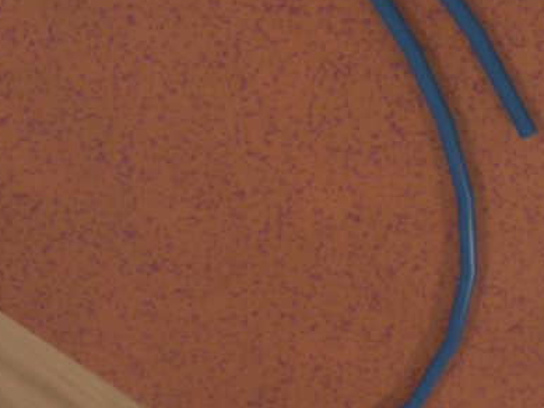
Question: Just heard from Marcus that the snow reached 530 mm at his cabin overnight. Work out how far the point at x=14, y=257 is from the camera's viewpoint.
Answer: approx. 243 mm

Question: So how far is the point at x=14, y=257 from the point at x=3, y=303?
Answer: approx. 17 mm

